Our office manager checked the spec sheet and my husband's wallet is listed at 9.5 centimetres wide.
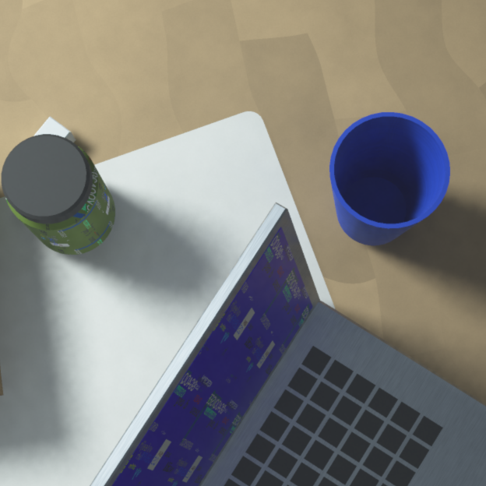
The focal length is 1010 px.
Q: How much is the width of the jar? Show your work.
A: Depth ≈ 67.6 cm
Edge pixels: (18, 218), (97, 171)
Size in pixels = sqrt((97 - 18)^2 + (218 - 171)^2) = 92 px
Actual size = depth * size in pixels / focal length = 67.6 * 92 / 1010 = 6.2 cm
